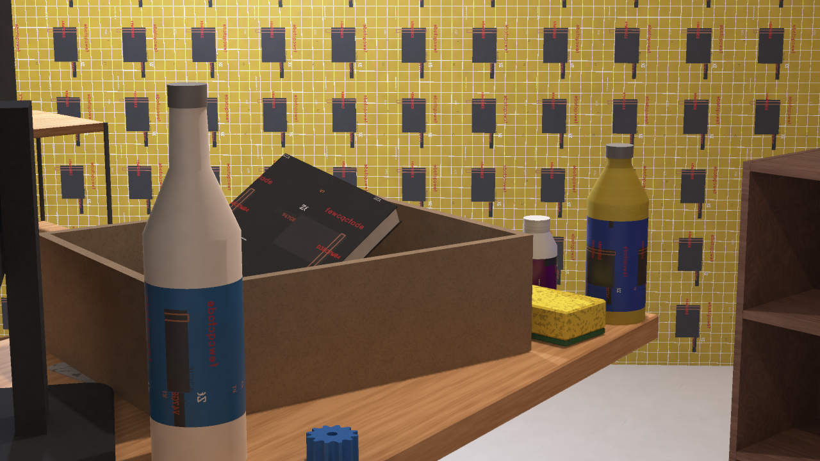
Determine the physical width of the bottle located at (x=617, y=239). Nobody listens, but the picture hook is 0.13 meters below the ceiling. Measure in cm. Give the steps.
Depth ≈ 148.9 cm
Opposite edges: (586, 233), (647, 234)
Size in pixels = √((647 − 586)² + (234 − 233)²) = 61 px
Focal length ≈ 1380 px
True size = depth × size in pixels / focal length = 148.9 × 61 / 1380 = 6.6 cm
